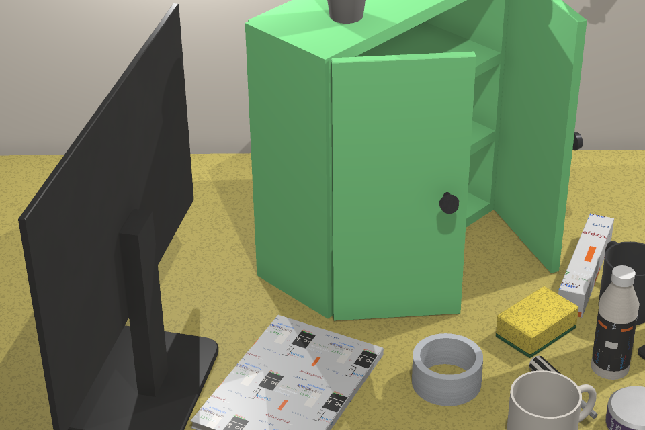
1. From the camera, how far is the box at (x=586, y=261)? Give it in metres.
2.04
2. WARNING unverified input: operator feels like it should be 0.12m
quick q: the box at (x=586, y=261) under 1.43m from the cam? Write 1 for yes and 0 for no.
0
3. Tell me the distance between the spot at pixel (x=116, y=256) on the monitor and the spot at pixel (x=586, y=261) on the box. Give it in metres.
0.73
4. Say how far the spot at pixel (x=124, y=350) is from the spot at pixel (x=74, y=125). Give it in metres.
0.56
